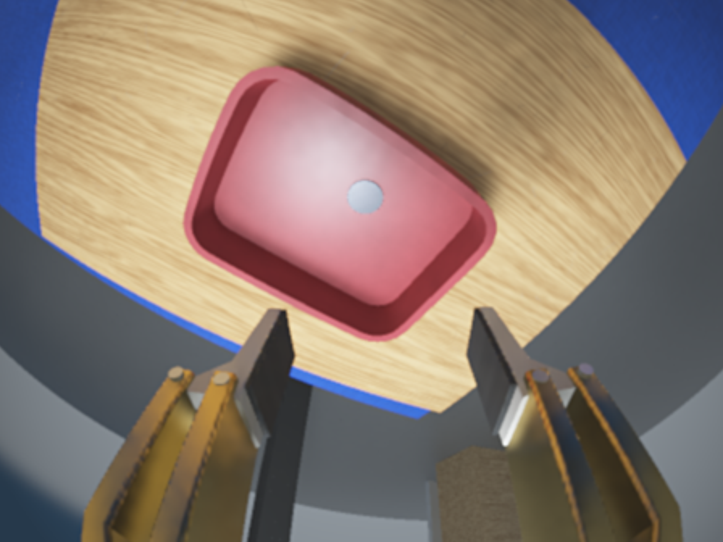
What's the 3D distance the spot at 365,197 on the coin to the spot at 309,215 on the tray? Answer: Approximately 42 mm.
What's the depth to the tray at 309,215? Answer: Approximately 211 mm.
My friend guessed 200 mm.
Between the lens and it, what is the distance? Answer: Approximately 211 mm.
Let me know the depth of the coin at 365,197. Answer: Approximately 200 mm.
